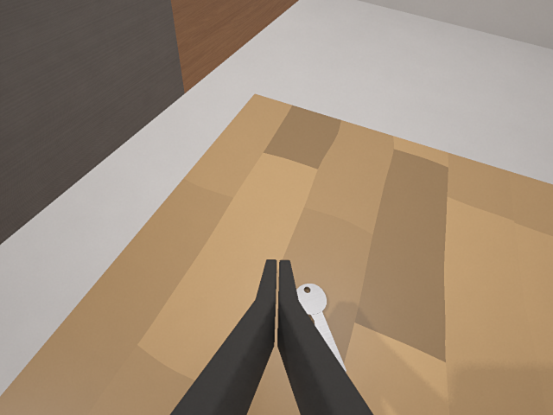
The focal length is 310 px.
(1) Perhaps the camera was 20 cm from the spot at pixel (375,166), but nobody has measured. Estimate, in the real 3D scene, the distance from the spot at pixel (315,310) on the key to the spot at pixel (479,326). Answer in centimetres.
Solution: 9.6 cm
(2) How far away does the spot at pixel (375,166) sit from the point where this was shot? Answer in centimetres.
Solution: 25.7 cm
